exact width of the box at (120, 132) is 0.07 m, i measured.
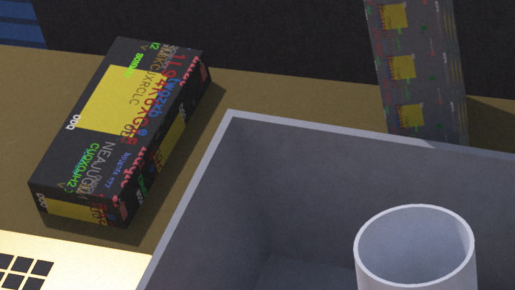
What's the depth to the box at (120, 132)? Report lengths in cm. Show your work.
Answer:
True span: about 7.0 cm (from the question)
Opposite edges: (75, 104), (167, 157)
Span in pixels = sqrt((167 - 75)^2 + (157 - 104)^2) = 106 px
Focal length: about 2030 px
Depth = focal length * true span / span in pixels = 2030 * 7.0 / 106 = 134.1 cm
